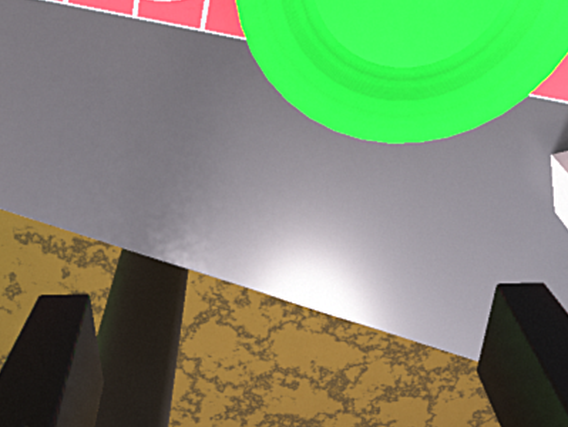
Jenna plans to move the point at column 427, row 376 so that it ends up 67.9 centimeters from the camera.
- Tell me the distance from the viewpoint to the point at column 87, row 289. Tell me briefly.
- Along the camera's viewing axis, the point at column 87, row 289 is 152.3 centimeters out.
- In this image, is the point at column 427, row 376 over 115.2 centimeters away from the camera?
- yes
